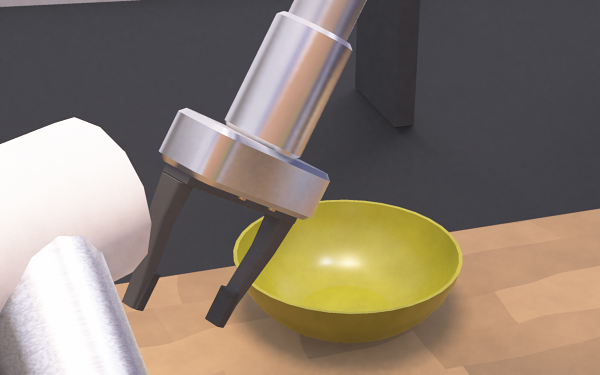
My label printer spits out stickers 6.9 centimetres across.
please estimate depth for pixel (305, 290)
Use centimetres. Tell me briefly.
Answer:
About 110.7 cm from the camera.
